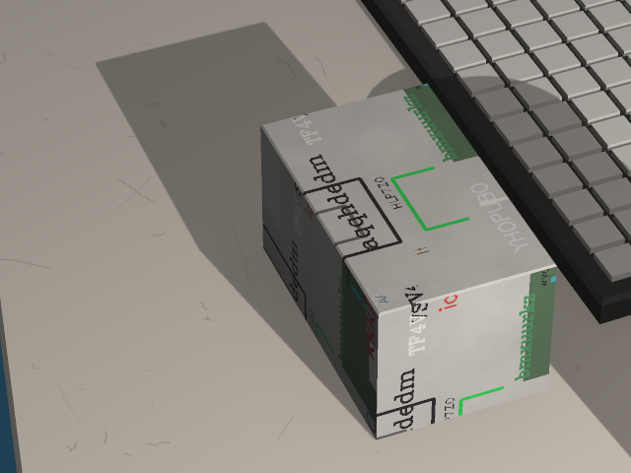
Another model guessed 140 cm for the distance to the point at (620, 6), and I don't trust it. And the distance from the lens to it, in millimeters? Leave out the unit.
1213
